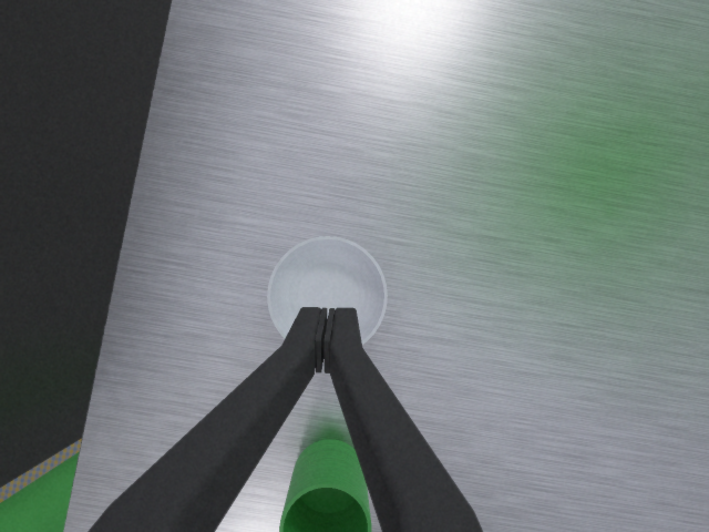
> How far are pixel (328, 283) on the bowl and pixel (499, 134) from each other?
0.238 meters.
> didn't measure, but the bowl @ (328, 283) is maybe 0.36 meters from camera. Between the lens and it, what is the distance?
0.349 meters.
